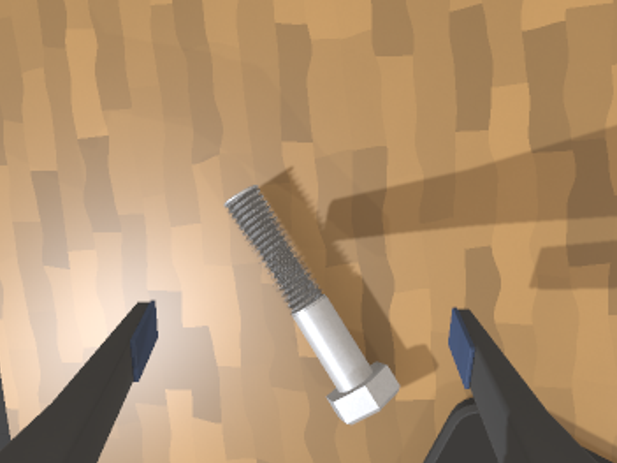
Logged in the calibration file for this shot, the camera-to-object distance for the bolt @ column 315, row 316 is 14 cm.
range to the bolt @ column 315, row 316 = 14 cm
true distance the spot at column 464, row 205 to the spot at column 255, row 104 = 5.5 cm
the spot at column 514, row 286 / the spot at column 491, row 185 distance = 2.3 cm
